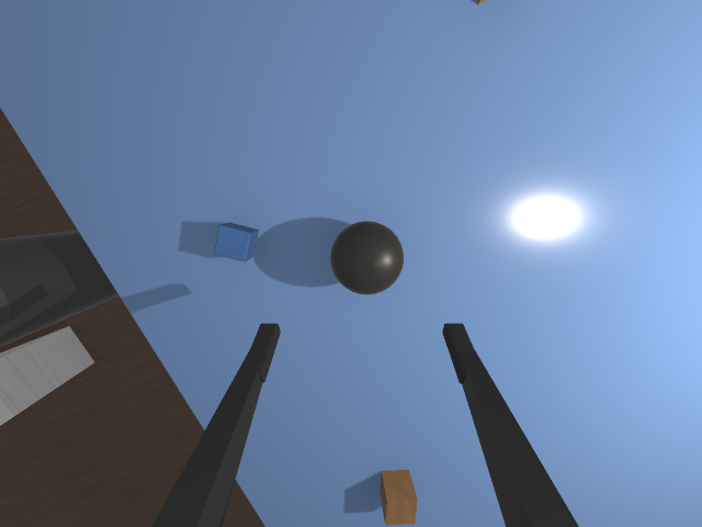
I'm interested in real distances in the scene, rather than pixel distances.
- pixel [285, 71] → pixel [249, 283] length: 17 cm
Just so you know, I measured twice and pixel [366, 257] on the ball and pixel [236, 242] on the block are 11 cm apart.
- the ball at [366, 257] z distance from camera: 19.4 cm
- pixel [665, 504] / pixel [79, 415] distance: 208.2 cm
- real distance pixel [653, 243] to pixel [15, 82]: 58.8 cm
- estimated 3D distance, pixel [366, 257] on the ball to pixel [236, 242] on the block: 11 cm
